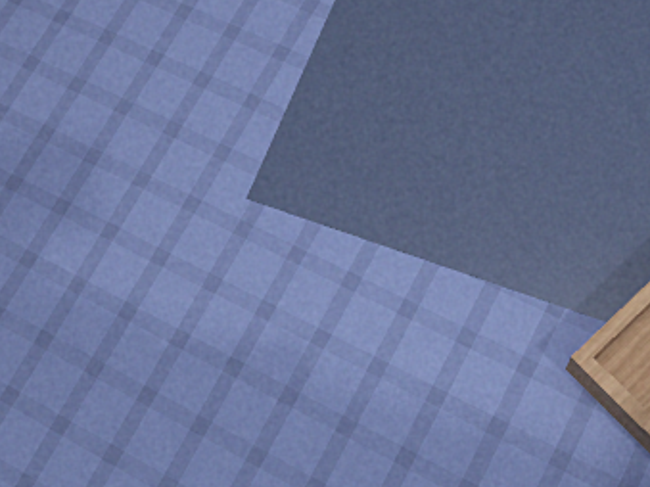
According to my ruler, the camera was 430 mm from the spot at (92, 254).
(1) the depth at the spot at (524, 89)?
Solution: 410 mm.
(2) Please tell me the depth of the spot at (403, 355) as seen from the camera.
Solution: 382 mm.
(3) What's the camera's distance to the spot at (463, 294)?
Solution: 385 mm.
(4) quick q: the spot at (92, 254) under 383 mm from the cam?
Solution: No.
